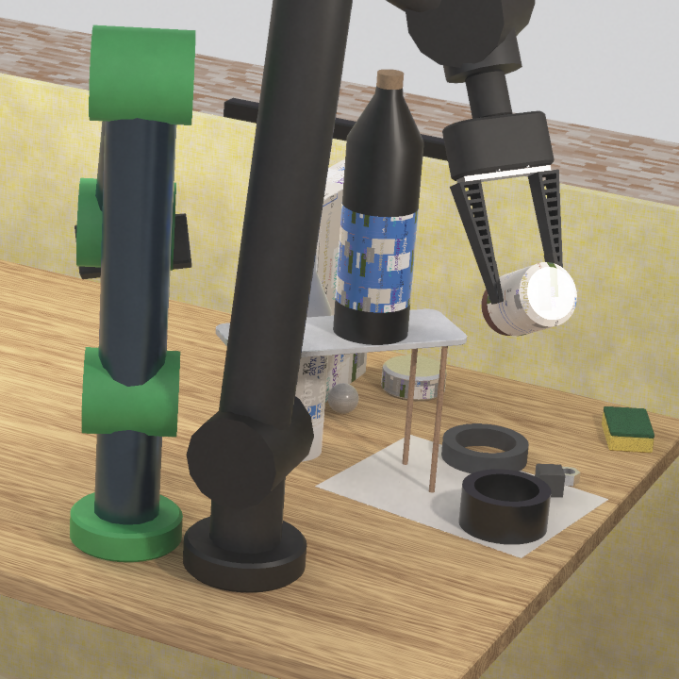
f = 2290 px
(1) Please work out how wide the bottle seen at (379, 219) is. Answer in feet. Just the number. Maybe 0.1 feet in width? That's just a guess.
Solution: 0.3
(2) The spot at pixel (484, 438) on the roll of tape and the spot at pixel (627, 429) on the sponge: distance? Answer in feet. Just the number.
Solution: 0.6
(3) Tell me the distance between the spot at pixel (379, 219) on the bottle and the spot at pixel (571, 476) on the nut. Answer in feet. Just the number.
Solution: 1.4
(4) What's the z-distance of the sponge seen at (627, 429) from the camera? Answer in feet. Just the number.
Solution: 9.5
